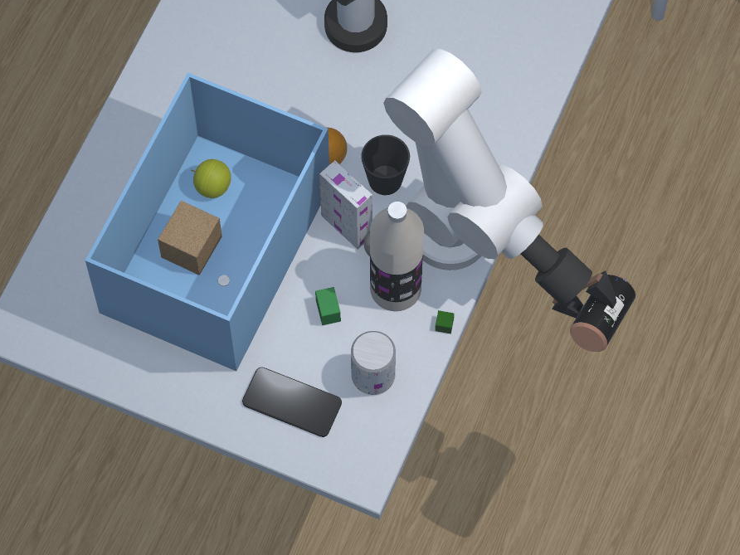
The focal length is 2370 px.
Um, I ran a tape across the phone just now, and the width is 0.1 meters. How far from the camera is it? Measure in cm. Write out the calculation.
True span = 10.0 cm (from the question)
Endpoints: (284, 421), (299, 382)
Span in the image = sqrt((299 - 284)**2 + (421 - 382)**2) = 42 px
Distance = focal length * true span / span in the image = 2370 * 10.0 / 42 = 564.3 cm
